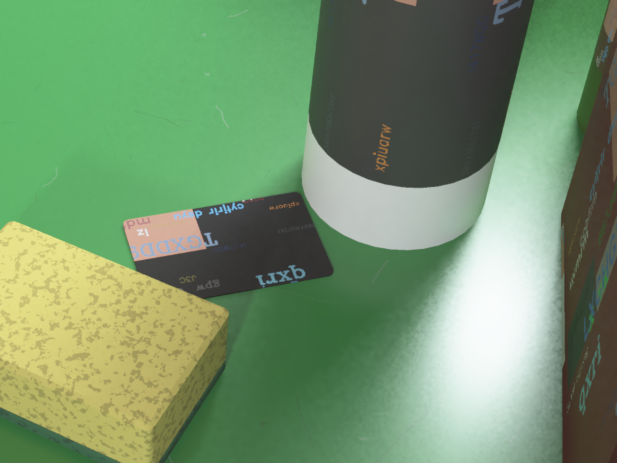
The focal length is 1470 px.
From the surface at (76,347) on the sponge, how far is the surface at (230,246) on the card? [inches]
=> 4.6
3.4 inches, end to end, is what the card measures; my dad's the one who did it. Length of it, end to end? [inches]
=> 3.4
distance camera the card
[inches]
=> 26.5
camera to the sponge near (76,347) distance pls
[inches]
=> 22.9
